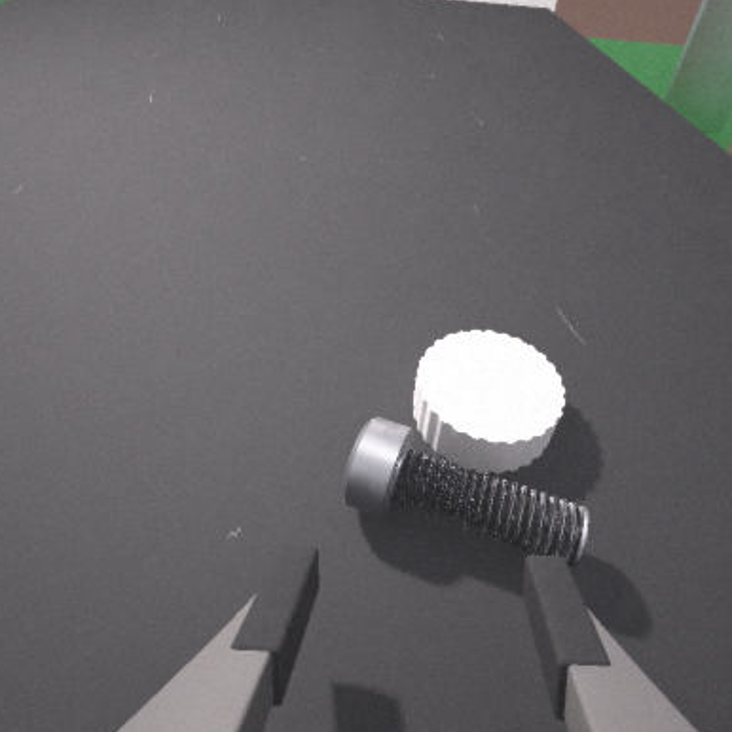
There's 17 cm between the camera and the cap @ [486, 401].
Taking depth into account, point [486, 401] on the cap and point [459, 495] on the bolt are 3.7 cm apart.
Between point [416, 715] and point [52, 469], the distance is 12.9 cm.
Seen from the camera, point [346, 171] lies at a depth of 32 cm.
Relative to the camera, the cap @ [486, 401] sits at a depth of 17 cm.
